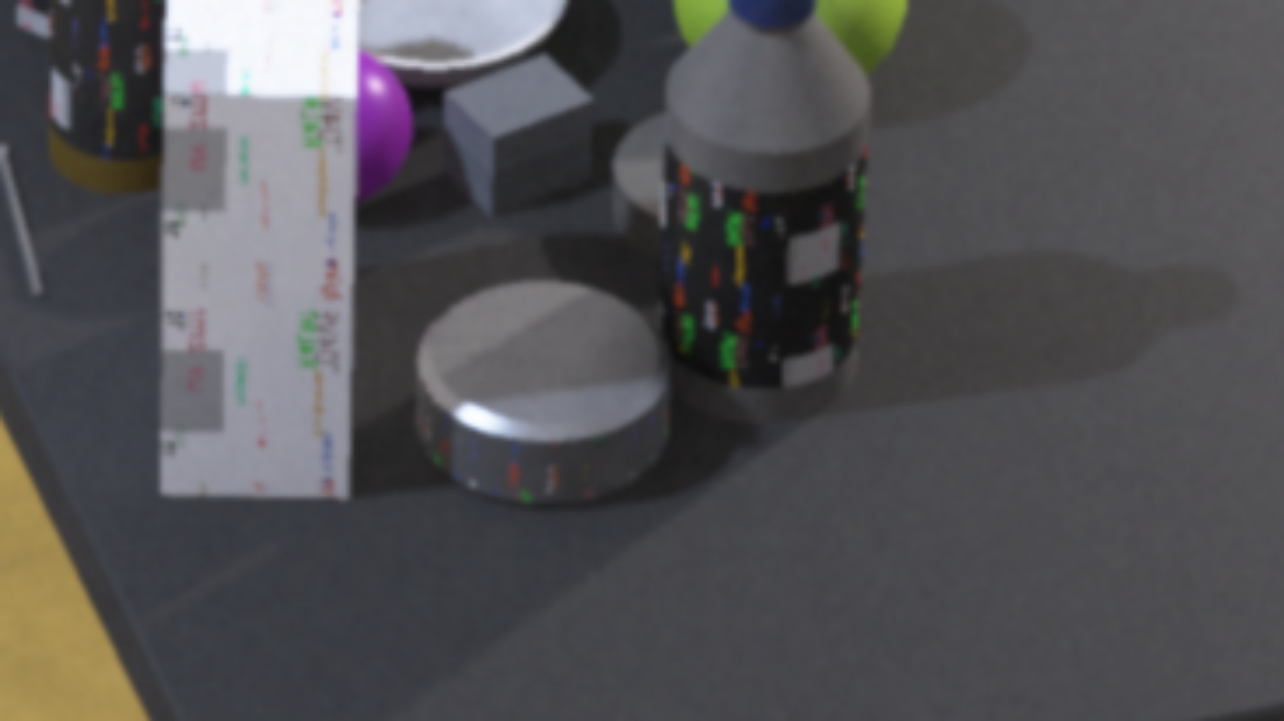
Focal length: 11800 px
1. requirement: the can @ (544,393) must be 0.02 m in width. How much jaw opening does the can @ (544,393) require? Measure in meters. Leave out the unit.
0.08
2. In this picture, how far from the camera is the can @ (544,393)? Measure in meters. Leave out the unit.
3.96
